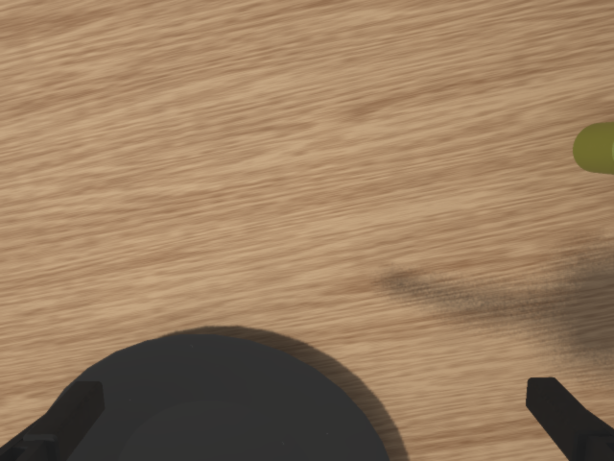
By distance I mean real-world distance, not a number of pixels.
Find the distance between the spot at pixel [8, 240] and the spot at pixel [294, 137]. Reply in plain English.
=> I'd say 0.177 m.
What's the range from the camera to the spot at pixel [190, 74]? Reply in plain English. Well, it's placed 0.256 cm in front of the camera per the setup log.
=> That 0.256 cm doesn't fit this picture. I'd estimate 0.256 m.
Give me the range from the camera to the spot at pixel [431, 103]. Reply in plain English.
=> Around 0.252 m.
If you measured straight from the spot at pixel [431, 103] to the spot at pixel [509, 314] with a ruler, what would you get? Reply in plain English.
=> Approximately 0.126 m.
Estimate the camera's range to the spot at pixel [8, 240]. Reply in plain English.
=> That's 0.277 m.
